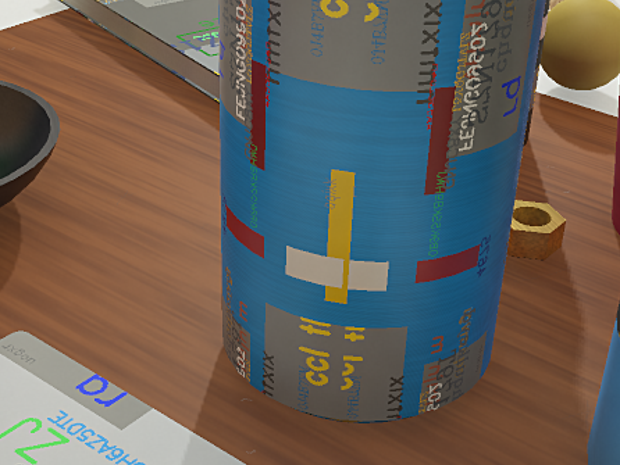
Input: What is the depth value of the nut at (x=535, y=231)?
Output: The depth is 0.331 meters.
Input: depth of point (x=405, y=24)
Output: Its depth is about 0.206 meters.
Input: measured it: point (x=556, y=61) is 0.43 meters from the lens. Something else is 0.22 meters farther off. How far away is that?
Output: That comes to 0.65 meters.
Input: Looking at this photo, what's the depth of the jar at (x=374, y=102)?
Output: 0.212 meters.
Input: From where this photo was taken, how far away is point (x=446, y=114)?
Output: Depth: 0.216 meters.
